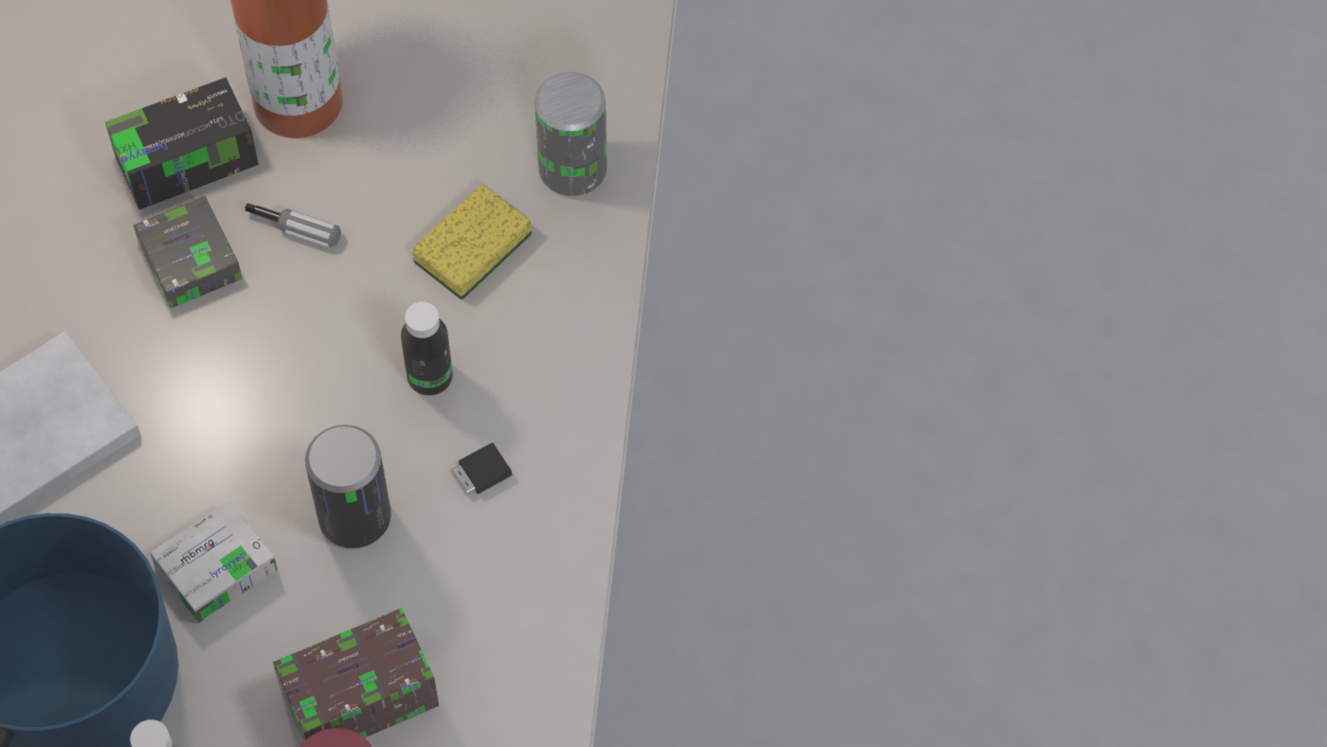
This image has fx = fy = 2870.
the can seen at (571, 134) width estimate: 0.06 meters
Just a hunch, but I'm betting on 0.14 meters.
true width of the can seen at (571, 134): 0.06 meters
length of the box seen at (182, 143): 0.13 meters
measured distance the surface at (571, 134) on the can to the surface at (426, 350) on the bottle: 0.25 meters
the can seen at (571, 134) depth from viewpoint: 2.66 meters
